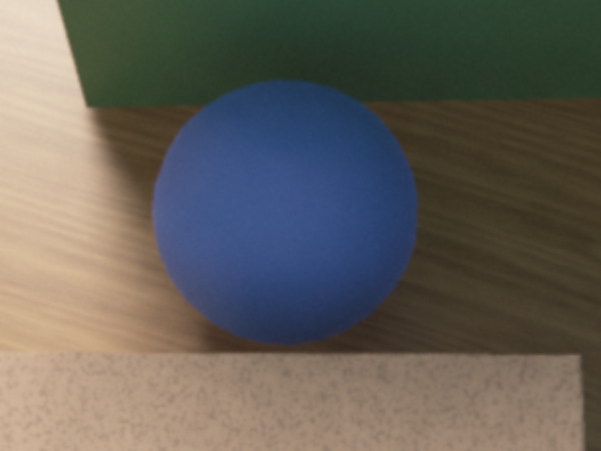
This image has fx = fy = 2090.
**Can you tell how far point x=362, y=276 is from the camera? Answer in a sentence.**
I'd say 19.9 inches.

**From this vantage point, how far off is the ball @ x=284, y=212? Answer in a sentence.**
It's roughly 19.5 inches from the lens.

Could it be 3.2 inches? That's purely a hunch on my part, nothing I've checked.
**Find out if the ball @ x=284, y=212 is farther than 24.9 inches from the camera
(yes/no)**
No.

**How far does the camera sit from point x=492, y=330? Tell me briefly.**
21.6 inches or so.

